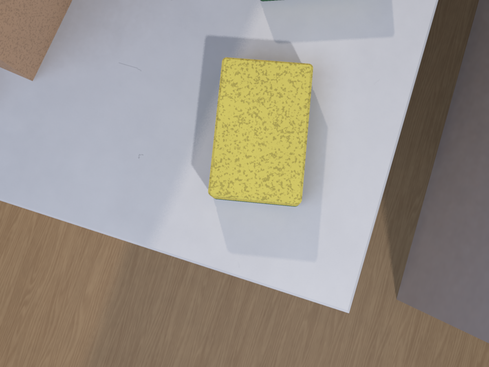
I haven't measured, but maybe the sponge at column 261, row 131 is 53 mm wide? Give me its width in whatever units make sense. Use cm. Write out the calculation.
Distance ≈ 36.4 cm
Edges: (214, 127), (307, 135)
Apparent span = √((307 - 214)² + (135 - 127)²) = 93 px
Focal length ≈ 480 px
Real span = distance × apparent span / focal length = 36.4 × 93 / 480 = 7.1 cm
